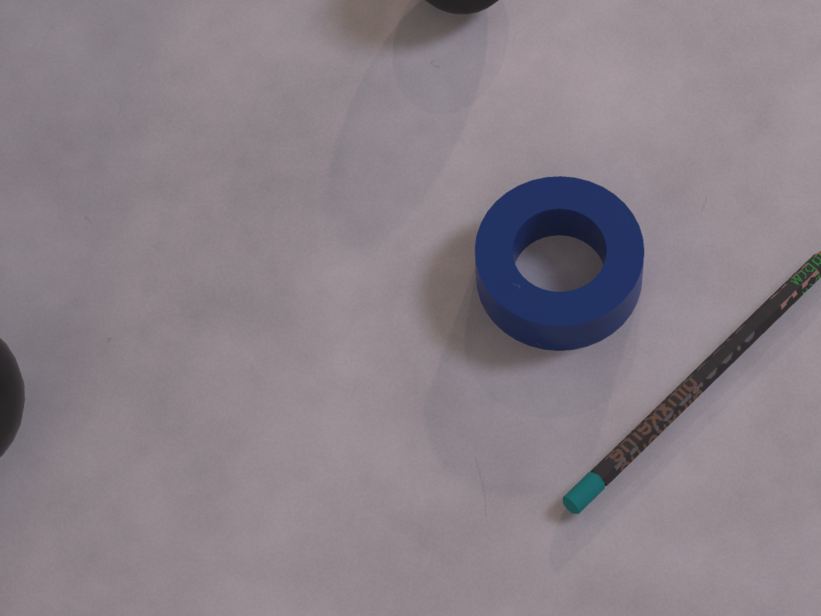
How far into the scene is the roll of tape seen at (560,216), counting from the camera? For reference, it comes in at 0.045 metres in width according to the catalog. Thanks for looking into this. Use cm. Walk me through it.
Real span ~ 4.5 cm (given)
Endpoints: (475, 263), (643, 263)
Span in the image = 643 - 475 = 168 px
Focal length ~ 2690 px
Depth = focal length * real span / span in the image = 2690 * 4.5 / 168 = 72.1 cm
